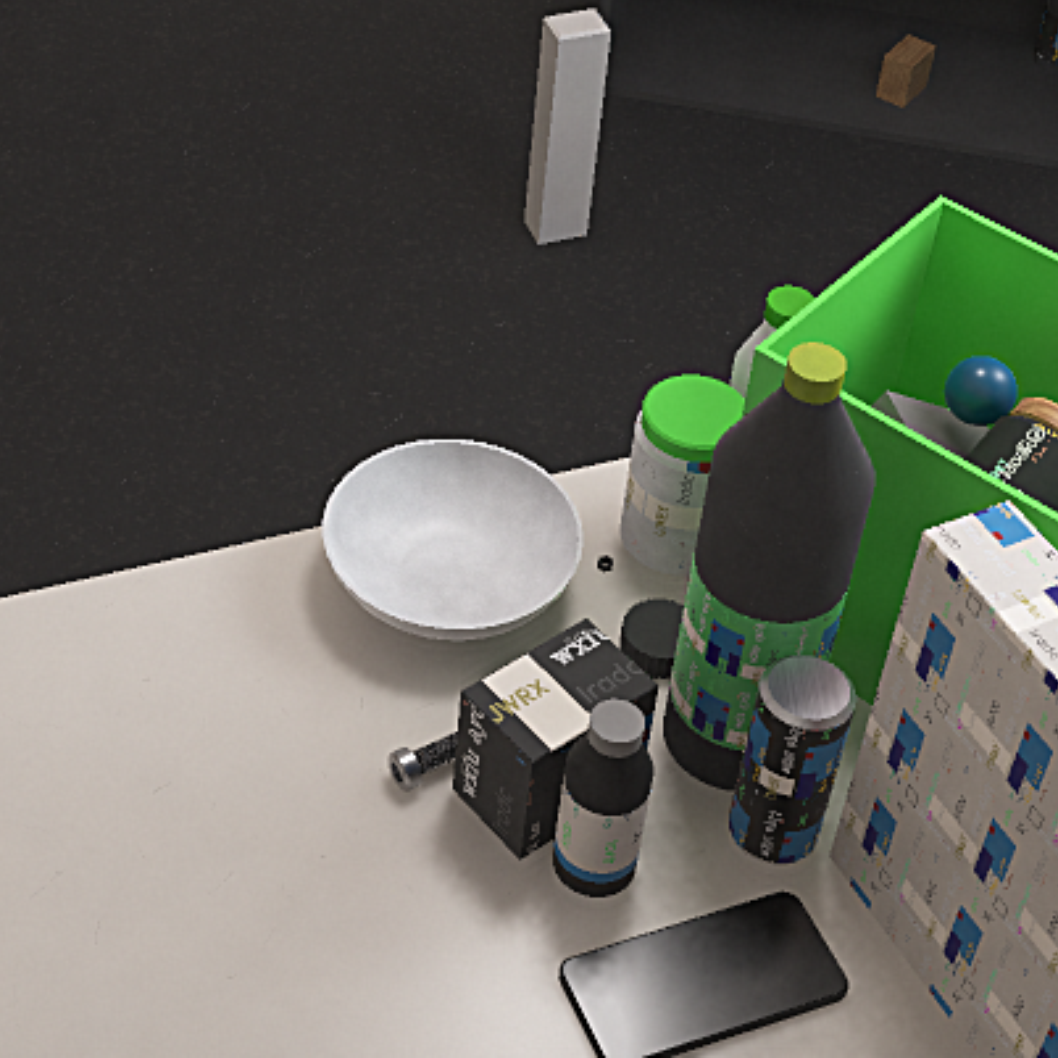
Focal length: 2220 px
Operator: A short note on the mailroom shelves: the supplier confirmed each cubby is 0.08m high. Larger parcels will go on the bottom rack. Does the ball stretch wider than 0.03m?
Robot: Yes
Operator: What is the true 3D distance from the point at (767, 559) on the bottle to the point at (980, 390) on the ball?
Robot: Approximately 0.22m
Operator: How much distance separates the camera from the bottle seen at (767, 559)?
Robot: Approximately 1.2m
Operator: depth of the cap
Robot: Approximately 1.4m
